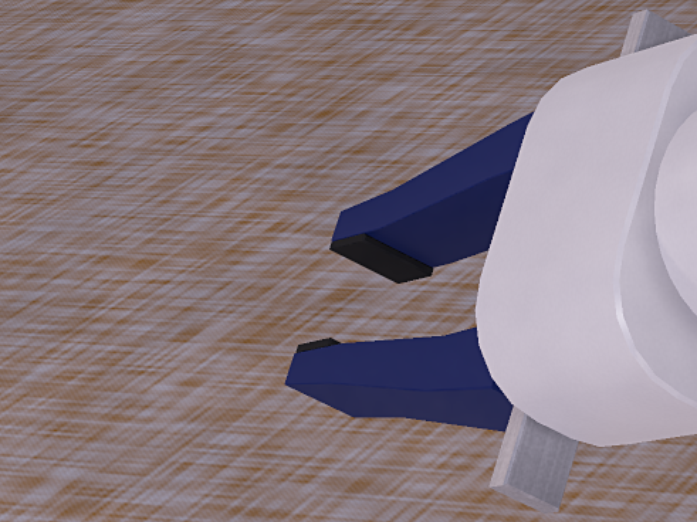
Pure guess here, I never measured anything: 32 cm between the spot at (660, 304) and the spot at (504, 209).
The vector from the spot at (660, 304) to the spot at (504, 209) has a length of 5 cm.
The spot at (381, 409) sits 78 cm from the camera.
